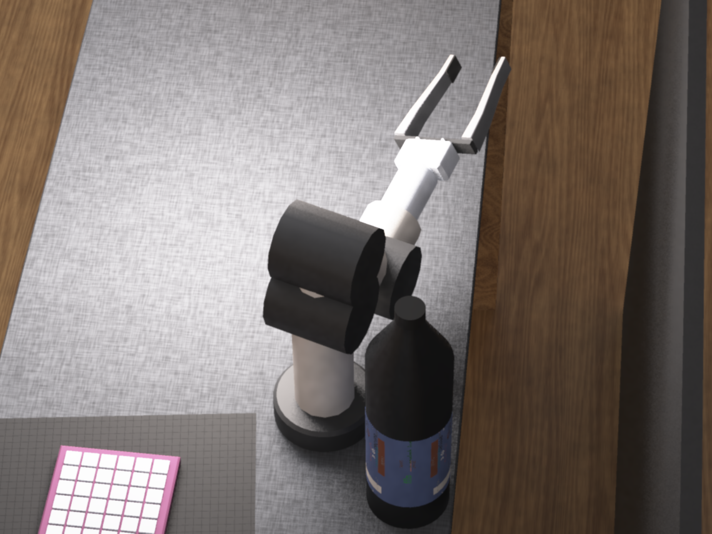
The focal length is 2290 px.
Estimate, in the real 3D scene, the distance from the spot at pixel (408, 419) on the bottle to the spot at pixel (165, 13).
about 2.8 feet
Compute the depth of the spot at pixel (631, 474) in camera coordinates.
about 10 feet
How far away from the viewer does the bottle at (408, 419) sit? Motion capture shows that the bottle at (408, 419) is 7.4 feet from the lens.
7.4 feet
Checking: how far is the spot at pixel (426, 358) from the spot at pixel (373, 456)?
about 0.6 feet
